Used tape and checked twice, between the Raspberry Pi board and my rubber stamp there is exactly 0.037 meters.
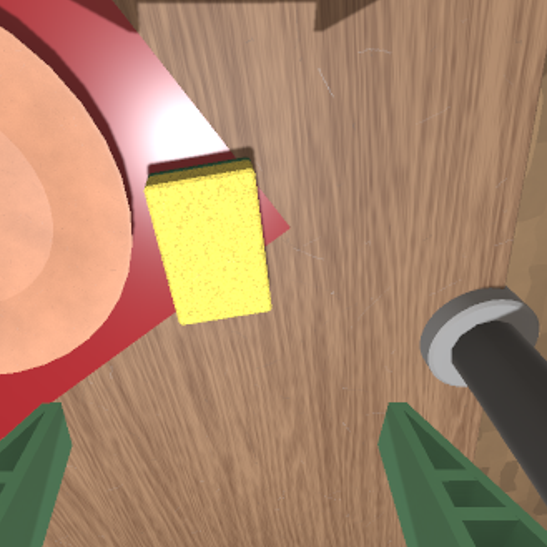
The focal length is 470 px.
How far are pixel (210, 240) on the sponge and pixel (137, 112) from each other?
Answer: approximately 0.088 meters
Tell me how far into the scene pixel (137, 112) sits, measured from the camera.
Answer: approximately 0.286 meters
